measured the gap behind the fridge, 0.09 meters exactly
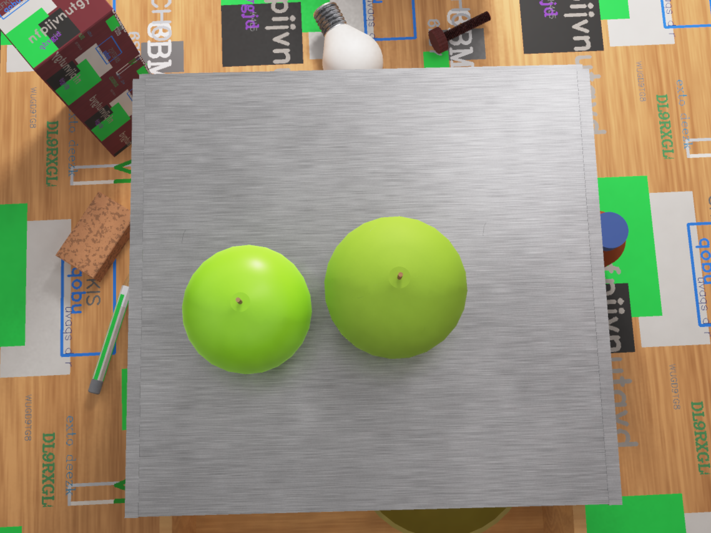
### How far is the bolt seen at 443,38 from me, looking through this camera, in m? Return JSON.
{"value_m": 0.8}

